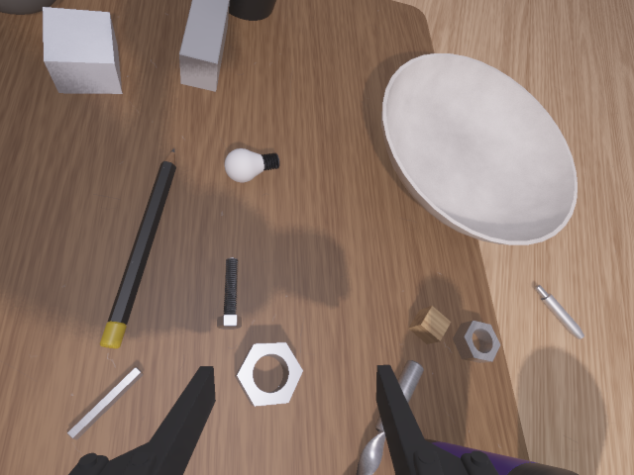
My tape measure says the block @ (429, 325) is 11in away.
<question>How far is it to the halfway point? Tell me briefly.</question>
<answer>That would be 5.5in.</answer>
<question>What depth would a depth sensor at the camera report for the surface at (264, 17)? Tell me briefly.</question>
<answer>14.8in.</answer>
